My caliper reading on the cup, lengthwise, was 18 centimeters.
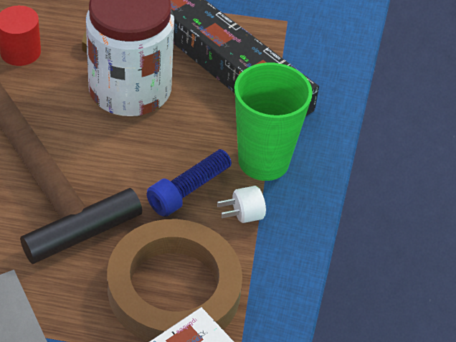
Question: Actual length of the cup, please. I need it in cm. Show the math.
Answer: True size = 18.0 cm (as stated)
No estimate is needed, so the answer is 18.0 cm.
